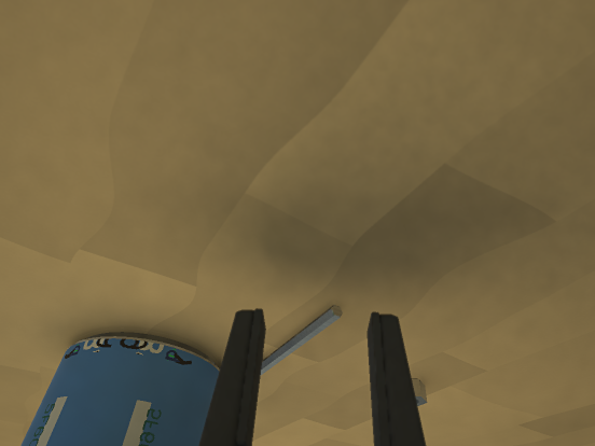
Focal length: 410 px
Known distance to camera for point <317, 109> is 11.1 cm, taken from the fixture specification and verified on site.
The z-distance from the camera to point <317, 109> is 11.1 cm.
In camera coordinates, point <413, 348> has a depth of 21.5 cm.
